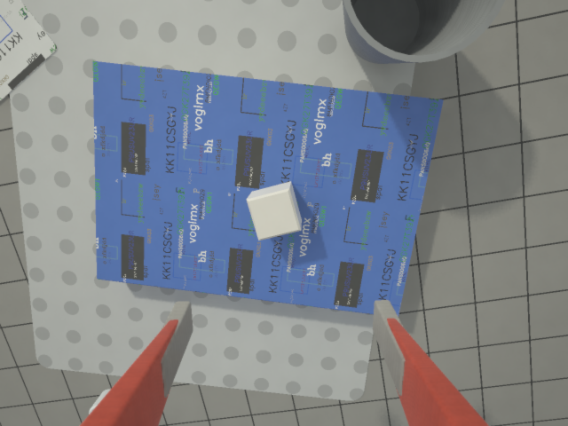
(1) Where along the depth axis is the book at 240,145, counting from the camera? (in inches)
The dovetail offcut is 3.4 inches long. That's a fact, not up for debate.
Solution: 10.2 inches
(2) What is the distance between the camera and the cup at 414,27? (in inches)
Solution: 10.1 inches
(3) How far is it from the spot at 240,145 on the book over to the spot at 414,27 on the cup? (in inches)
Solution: 5.6 inches
